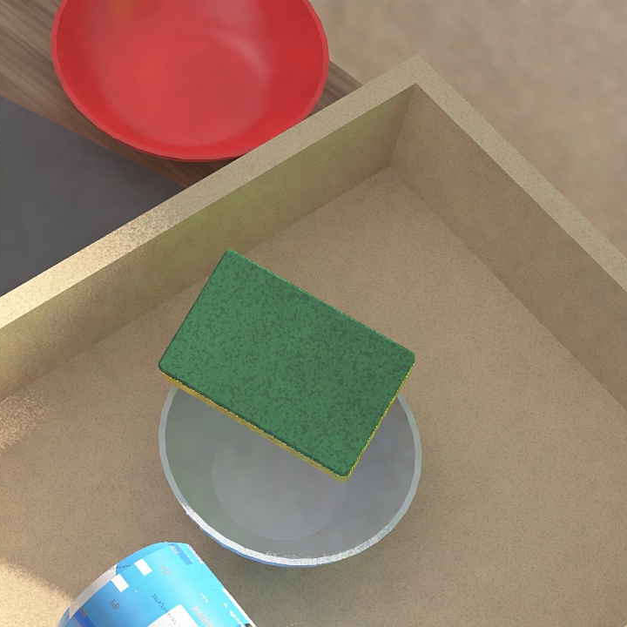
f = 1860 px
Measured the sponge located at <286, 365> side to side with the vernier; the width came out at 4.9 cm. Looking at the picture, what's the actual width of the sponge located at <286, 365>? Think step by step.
Actual span ≈ 4.9 cm (your figure)
Answer: 4.9 cm
